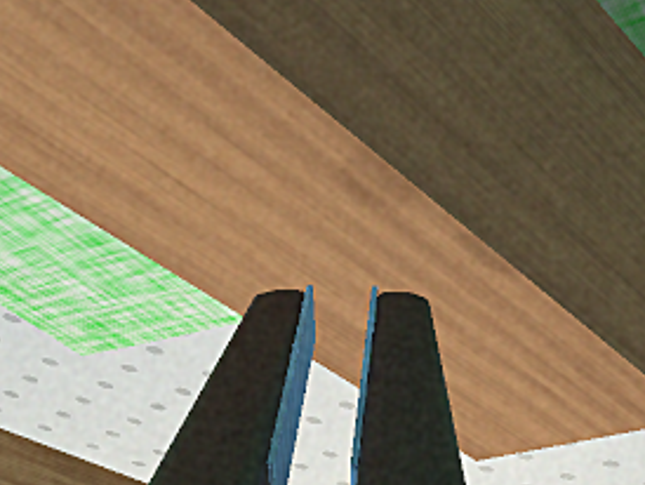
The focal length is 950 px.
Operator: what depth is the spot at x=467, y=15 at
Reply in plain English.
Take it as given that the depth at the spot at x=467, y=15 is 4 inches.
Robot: The spot at x=467, y=15 has a depth from the camera of 4 inches.
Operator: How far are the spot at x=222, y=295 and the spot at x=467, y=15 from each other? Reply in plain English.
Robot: The spot at x=222, y=295 and the spot at x=467, y=15 are 1.7 inches apart.
